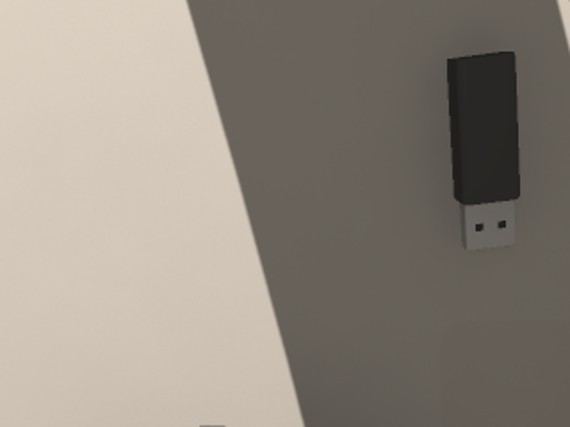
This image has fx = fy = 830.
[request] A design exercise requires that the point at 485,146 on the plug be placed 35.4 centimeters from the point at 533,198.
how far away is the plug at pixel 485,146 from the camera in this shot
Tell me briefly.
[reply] Estimated at 20.1 centimeters.
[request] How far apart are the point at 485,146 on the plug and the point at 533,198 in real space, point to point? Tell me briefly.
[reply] About 2.4 centimeters.
